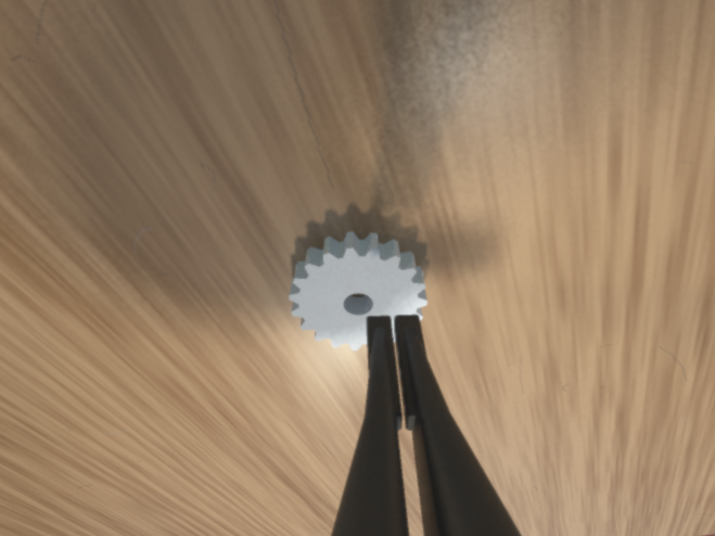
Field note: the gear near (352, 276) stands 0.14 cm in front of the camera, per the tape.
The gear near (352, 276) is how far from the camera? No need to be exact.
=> About 0.14 meters, going by the photo. Is 0.14 cm a typo?
